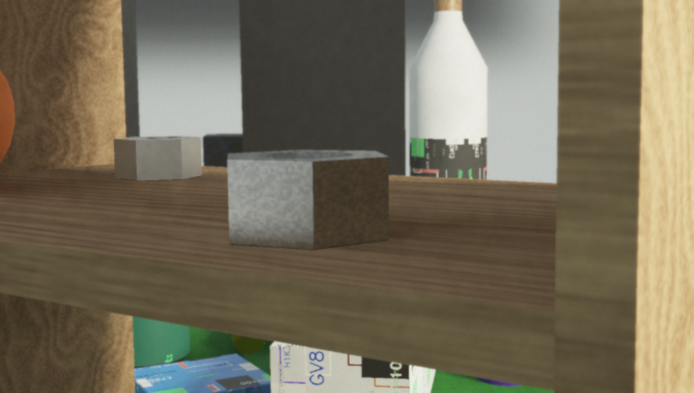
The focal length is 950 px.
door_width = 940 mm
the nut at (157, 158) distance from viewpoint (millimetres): 396
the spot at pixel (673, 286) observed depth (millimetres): 164
